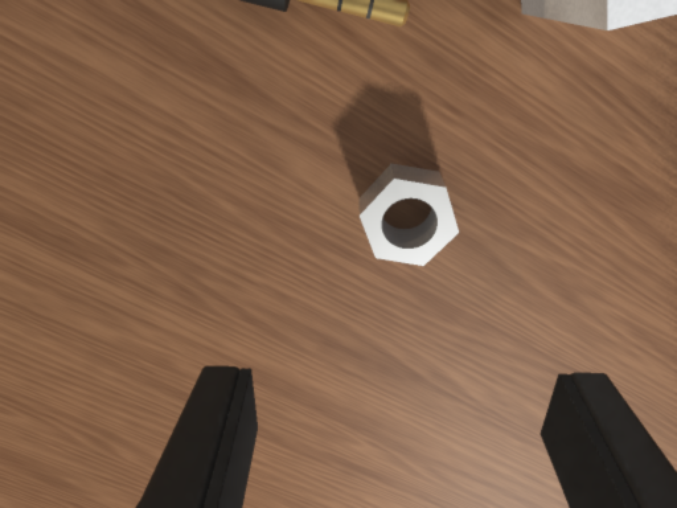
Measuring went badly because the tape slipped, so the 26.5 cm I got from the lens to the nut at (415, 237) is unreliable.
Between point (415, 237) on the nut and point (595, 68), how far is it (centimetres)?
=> 6.7 cm.
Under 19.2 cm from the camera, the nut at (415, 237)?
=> Yes.
